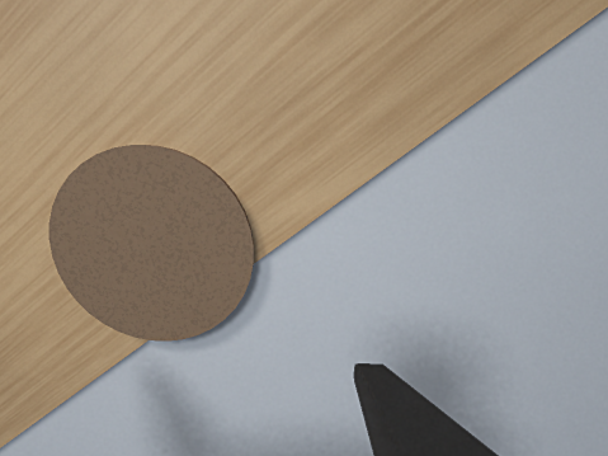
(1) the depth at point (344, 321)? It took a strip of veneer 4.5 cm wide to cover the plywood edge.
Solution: roughly 15.5 cm
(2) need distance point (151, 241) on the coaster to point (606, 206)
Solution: roughly 18.7 cm
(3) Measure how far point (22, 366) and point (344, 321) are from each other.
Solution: roughly 16.1 cm
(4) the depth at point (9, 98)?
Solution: roughly 12 cm
